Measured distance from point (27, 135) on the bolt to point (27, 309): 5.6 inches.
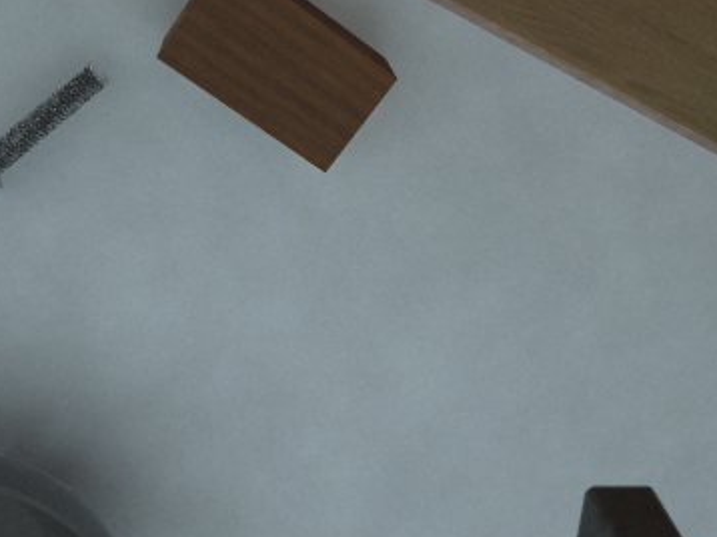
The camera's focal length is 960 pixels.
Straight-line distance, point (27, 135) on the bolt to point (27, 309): 5.6 inches.
